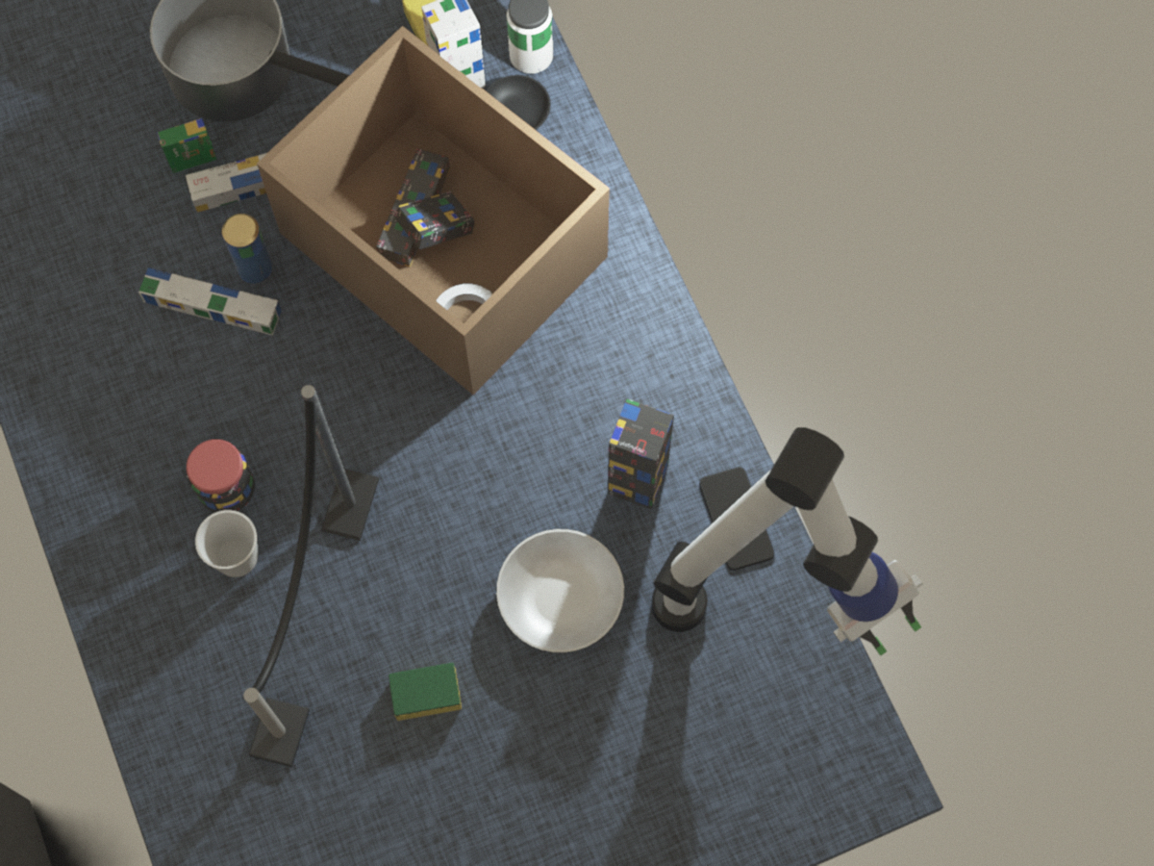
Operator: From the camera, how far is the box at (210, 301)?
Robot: Roughly 2.8 m.
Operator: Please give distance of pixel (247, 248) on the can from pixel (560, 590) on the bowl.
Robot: About 0.67 m, straight-line.
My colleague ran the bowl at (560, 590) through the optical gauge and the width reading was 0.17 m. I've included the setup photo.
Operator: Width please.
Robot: 0.17 m wide.
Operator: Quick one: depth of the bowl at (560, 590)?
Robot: The depth is 2.58 m.
